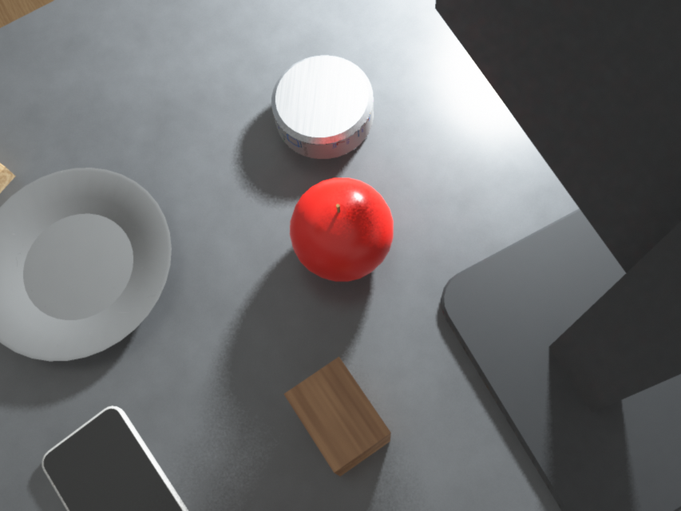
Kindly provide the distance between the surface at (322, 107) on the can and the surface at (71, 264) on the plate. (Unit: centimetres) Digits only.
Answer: 24.5
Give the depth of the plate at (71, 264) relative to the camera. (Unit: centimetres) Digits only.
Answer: 57.8
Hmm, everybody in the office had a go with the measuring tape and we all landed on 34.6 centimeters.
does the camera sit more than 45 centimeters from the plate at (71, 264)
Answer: Nope
